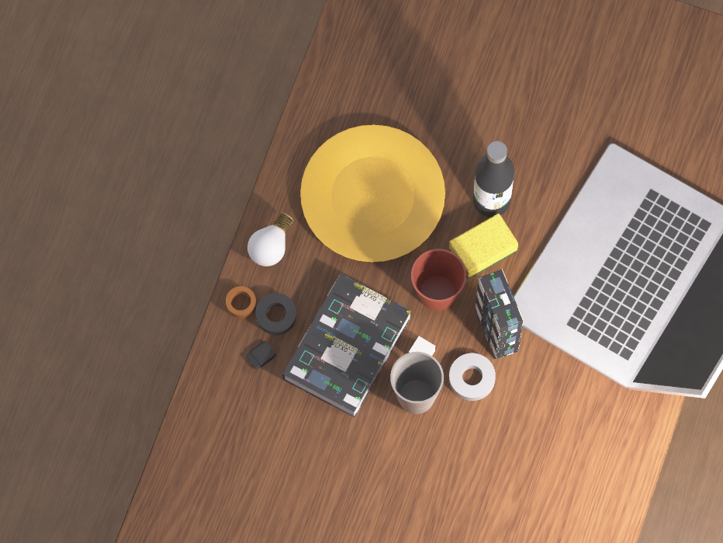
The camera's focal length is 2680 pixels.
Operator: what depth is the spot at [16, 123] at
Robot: The depth is 499 cm.
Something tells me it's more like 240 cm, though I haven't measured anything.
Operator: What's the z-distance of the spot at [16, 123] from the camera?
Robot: Roughly 499 cm from the viewpoint.
